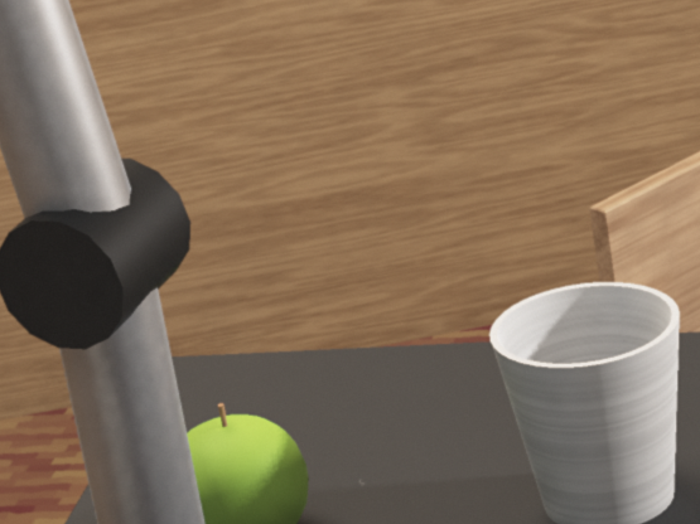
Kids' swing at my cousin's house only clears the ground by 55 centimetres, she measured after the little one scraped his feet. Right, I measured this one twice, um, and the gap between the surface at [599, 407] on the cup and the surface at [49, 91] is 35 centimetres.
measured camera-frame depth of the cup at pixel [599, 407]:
156 centimetres
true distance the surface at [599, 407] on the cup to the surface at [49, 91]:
35 centimetres
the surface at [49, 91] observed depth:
139 centimetres
